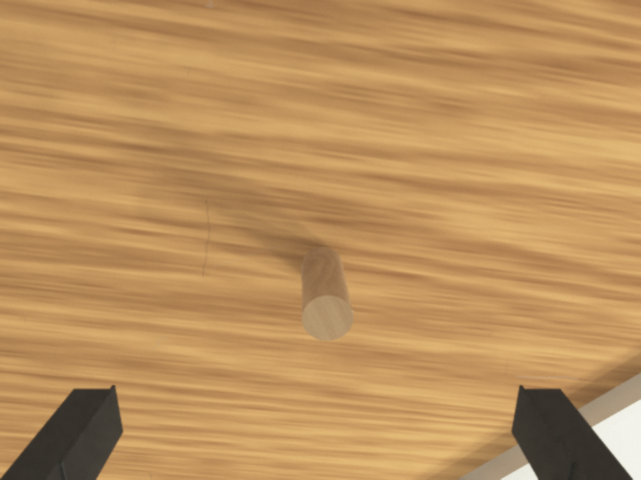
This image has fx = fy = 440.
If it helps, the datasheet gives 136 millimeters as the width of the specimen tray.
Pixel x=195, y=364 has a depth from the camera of 236 millimeters.
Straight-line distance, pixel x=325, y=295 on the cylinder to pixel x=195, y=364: 106 millimeters.
